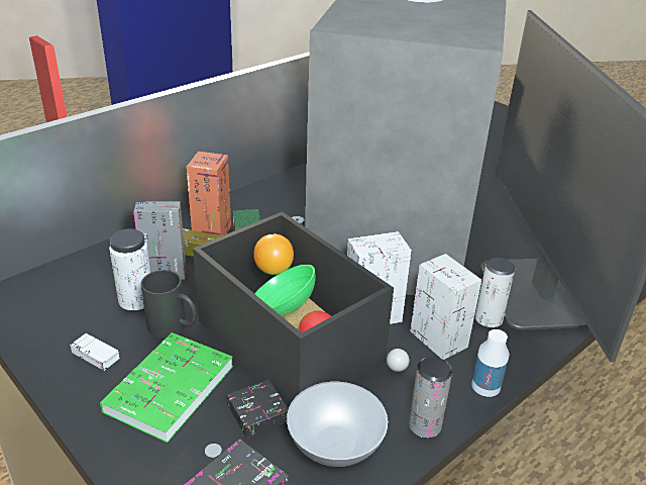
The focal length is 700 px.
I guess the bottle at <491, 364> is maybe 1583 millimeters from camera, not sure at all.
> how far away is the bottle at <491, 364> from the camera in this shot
About 1152 millimeters
